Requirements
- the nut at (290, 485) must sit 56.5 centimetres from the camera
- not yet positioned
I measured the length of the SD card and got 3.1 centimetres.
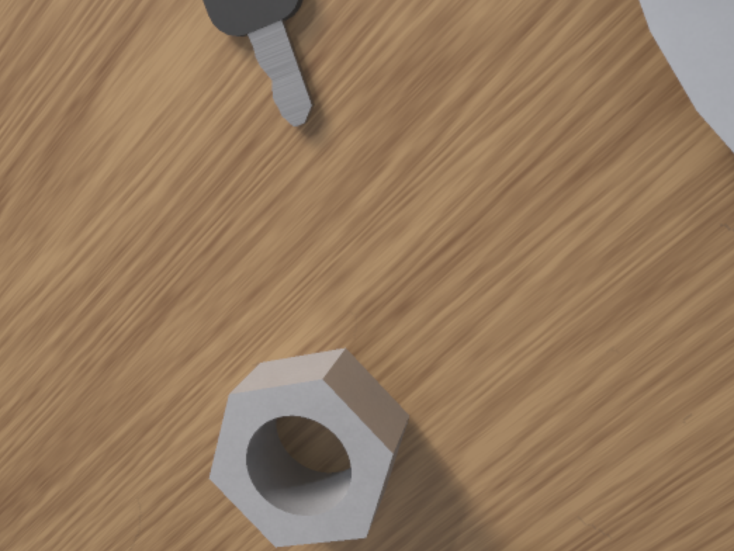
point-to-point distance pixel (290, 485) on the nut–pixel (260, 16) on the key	10.7 centimetres
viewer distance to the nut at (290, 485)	19.2 centimetres
